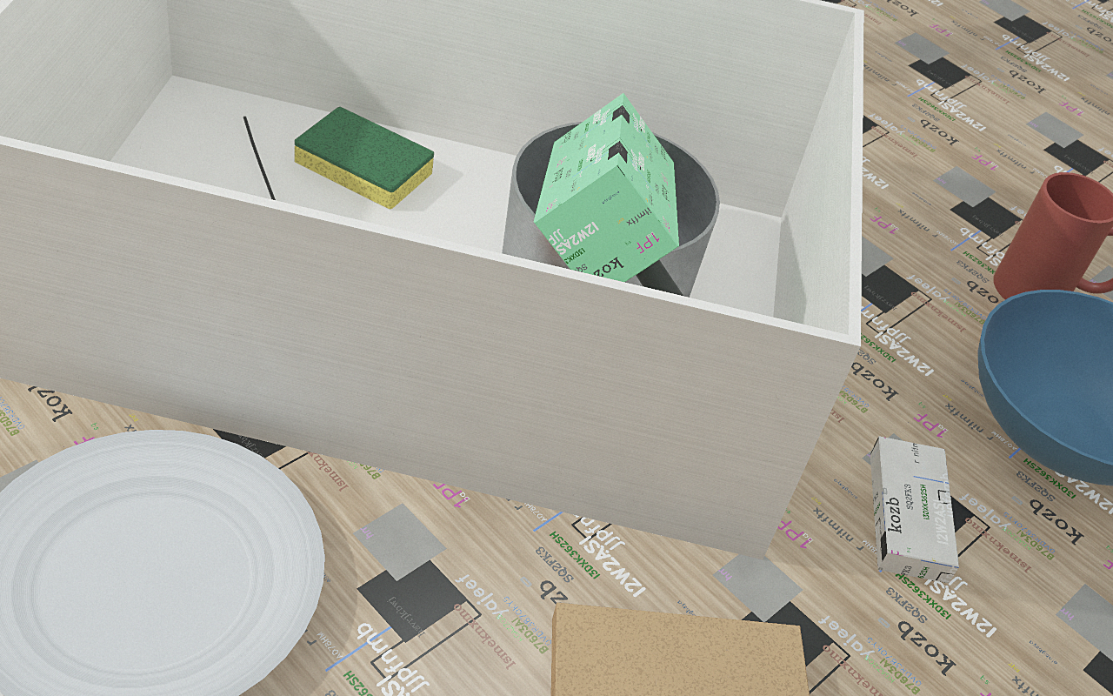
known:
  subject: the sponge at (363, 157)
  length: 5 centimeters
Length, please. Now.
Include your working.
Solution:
Real size = 5.0 cm (as stated)
Answer: 5.0 cm
